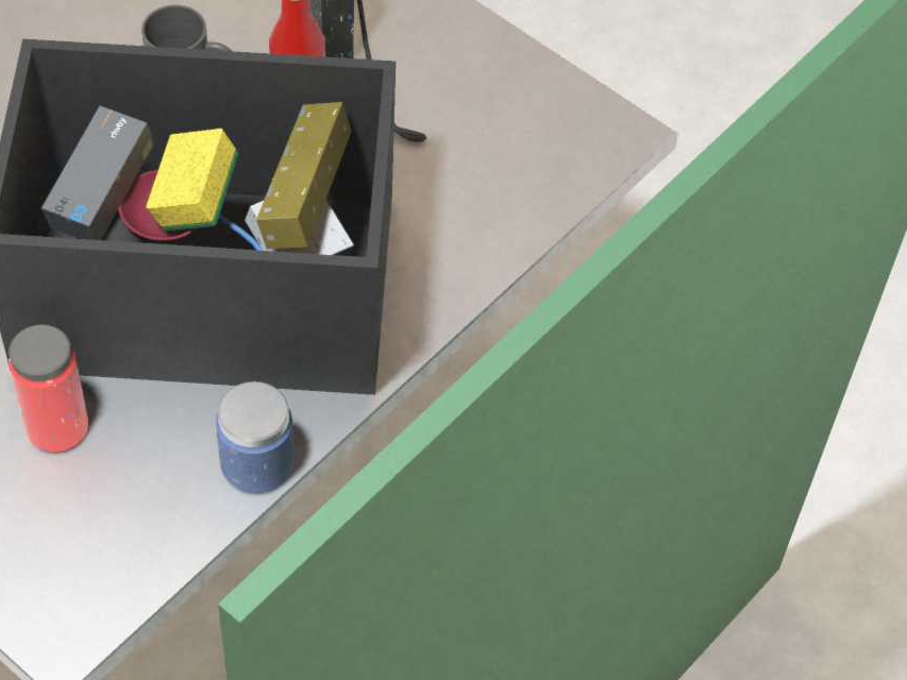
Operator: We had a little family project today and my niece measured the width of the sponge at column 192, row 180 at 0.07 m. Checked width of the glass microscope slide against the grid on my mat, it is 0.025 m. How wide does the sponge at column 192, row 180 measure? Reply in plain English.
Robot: The width of the sponge at column 192, row 180 is 0.07 m.
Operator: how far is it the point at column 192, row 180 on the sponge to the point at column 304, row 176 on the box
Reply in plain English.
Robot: The segment joining the point at column 192, row 180 on the sponge and the point at column 304, row 176 on the box has a length of 0.11 m.
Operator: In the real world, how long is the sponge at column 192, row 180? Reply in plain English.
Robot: The overall length of the sponge at column 192, row 180 works out to 0.1 m.
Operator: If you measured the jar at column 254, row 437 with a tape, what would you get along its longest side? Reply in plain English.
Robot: The overall length of the jar at column 254, row 437 works out to 0.11 m.
